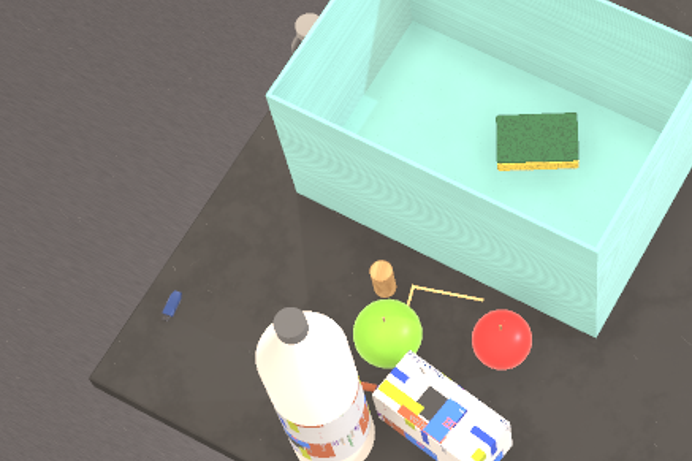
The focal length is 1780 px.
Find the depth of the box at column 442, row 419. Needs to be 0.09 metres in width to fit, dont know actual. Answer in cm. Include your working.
Physical size ≈ 7.6 cm
Opposite edges: (421, 447), (464, 390)
Size in the image = √((464 - 421)² + (447 - 390)²) = 71 px
Depth = focal length × physical size / size in the image = 1780 × 7.6 / 71 = 190.5 cm
